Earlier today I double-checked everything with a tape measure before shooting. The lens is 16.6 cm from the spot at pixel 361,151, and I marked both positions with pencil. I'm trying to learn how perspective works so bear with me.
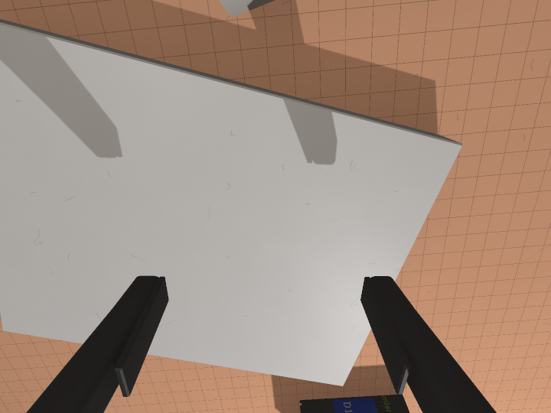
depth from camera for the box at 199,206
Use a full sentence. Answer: The box at 199,206 has a depth from the camera of 17.8 cm.
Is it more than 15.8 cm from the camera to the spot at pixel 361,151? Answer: Yep
